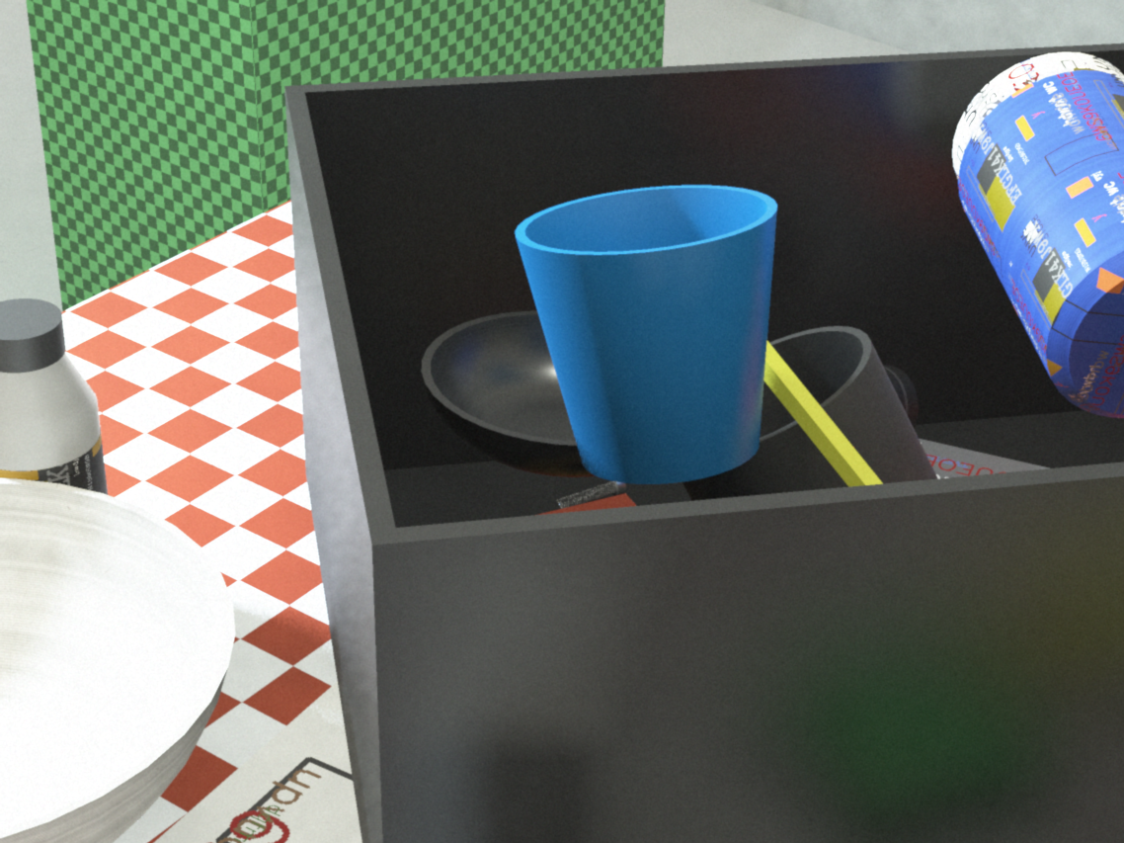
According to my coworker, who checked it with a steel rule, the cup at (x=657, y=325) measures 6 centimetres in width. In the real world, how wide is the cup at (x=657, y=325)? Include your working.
Actual size ≈ 6.0 cm (as stated)
Answer: 6.0 cm
